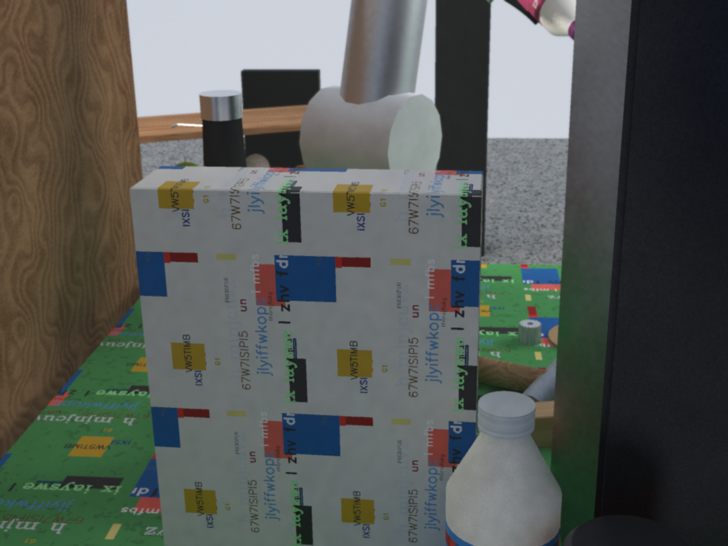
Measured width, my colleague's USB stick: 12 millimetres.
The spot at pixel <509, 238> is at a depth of 3548 millimetres.
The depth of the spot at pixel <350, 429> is 577 millimetres.
